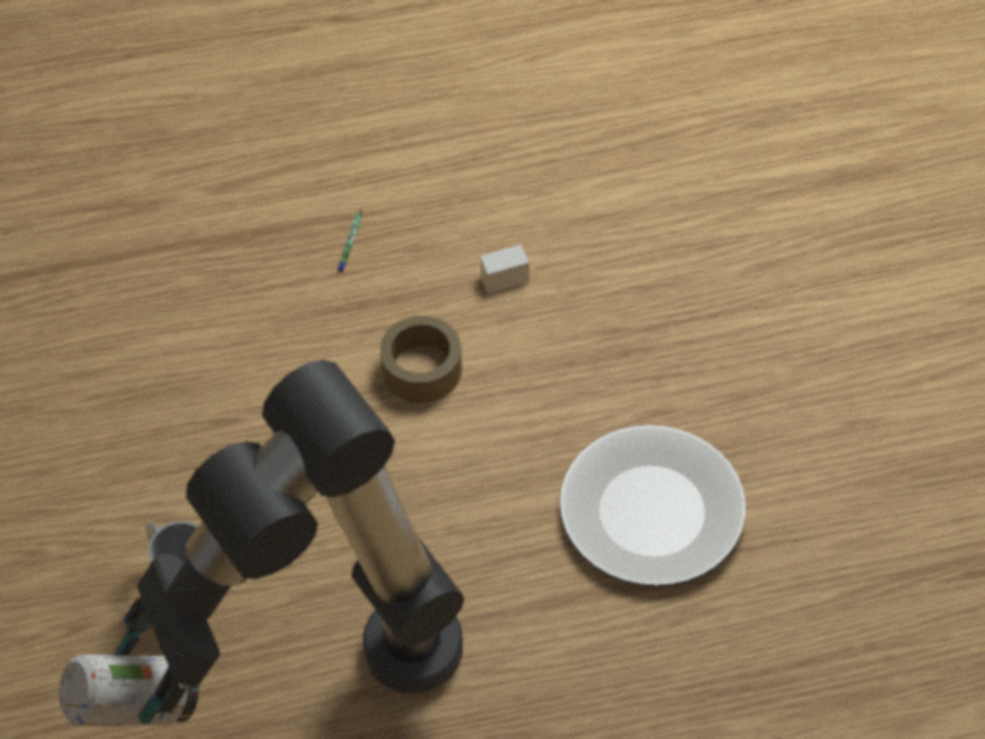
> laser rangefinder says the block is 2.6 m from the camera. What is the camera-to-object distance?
2.6 m.
